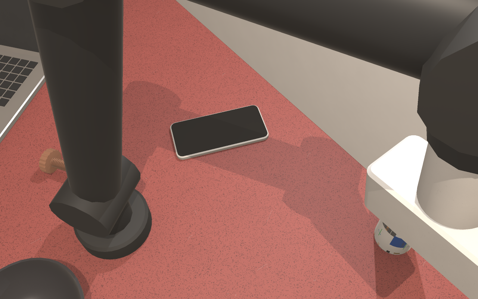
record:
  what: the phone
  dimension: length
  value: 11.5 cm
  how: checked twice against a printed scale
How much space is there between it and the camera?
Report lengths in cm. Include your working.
Physical size = 11.5 cm (your figure)
Endpoints: (173, 142), (263, 120)
Apparent size = √((263 - 173)² + (142 - 120)²) = 93 px
Focal length ≈ 450 px
Distance = focal length · physical size / apparent size = 450 · 11.5 / 93 = 55.6 cm
